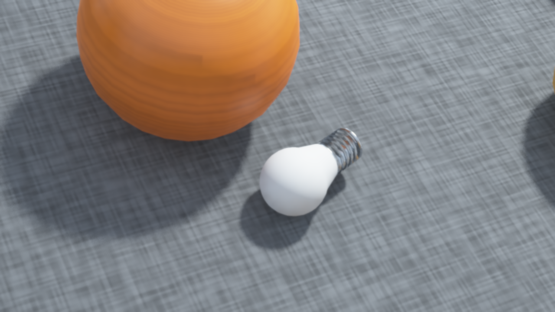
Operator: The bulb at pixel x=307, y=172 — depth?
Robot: 0.367 m
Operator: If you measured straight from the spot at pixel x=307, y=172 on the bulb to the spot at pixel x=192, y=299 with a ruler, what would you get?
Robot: 0.058 m
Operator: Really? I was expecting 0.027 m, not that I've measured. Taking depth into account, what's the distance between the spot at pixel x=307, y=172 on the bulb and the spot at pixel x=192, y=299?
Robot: 0.058 m
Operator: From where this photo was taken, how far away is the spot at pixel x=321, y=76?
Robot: 0.428 m
